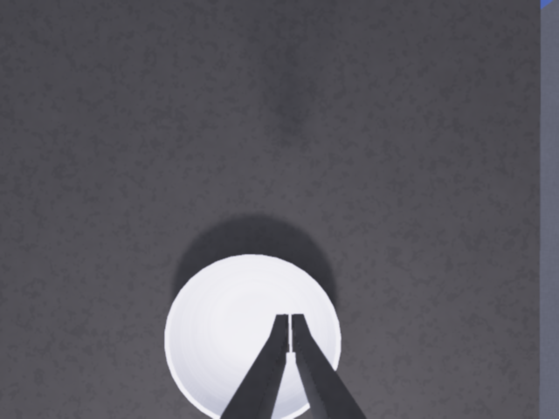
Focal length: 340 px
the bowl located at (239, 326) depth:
0.277 meters
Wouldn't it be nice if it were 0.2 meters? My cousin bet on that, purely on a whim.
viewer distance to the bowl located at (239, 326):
0.277 meters
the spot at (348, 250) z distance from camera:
0.277 meters
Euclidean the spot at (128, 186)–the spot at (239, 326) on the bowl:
0.144 meters
